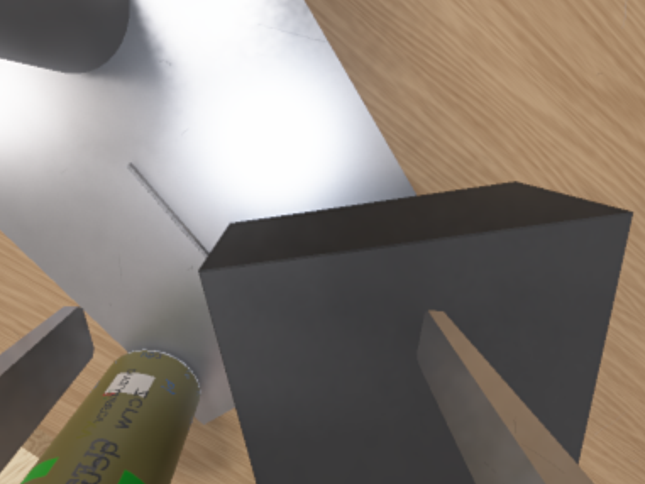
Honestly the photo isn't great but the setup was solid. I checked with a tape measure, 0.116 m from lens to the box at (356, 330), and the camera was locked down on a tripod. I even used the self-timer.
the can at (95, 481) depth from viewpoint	0.108 m
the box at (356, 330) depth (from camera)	0.116 m
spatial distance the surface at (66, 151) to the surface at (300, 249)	0.12 m
